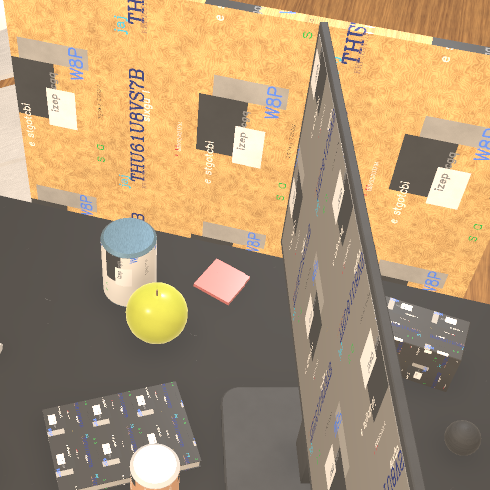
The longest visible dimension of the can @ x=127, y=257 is 0.11 m.
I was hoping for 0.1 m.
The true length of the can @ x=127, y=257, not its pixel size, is 0.11 m.
